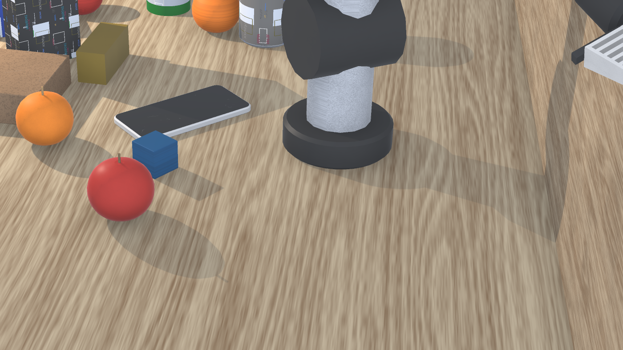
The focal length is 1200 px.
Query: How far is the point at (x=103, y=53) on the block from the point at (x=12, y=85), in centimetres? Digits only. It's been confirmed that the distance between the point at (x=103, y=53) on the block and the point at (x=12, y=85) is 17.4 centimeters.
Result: 17.4
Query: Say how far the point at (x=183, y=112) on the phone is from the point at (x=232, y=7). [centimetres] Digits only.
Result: 34
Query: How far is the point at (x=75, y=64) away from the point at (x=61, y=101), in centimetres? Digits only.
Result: 29.6
